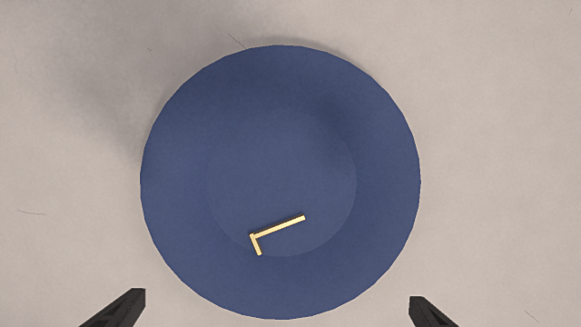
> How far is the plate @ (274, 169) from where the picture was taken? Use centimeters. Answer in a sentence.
Its depth is about 25 cm.
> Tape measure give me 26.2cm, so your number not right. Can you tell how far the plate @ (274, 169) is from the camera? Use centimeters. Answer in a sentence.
It's 26.2 cm, as stated.
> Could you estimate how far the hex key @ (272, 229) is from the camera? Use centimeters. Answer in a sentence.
That's 26.4 cm.
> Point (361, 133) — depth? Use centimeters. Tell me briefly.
Depth: 25.5 cm.
